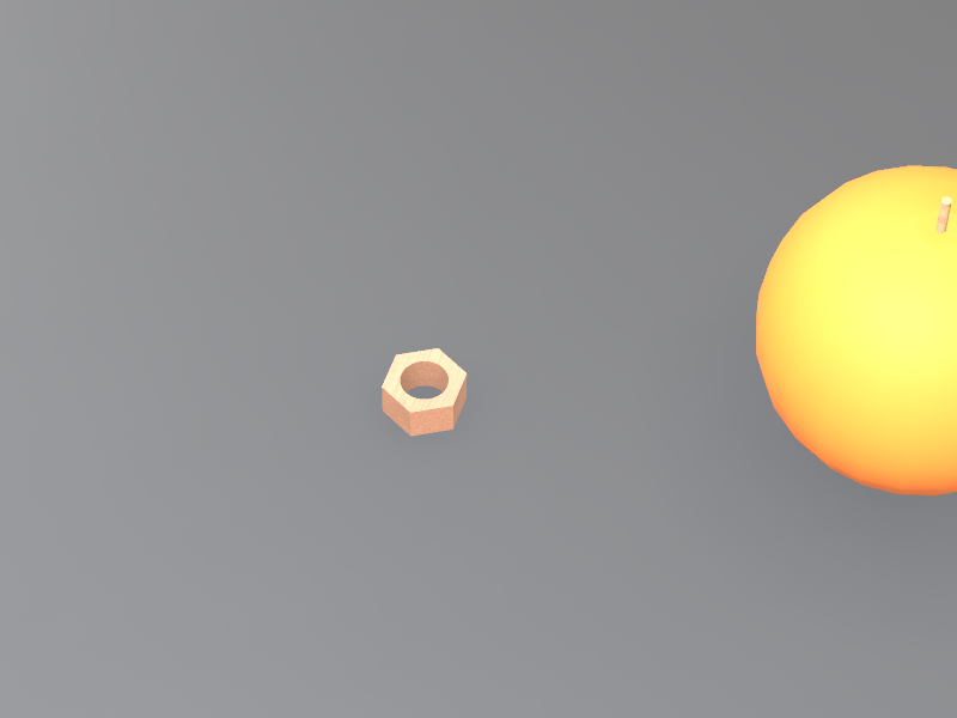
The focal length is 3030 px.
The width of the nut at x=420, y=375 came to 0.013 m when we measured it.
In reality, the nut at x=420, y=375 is 0.013 m wide.
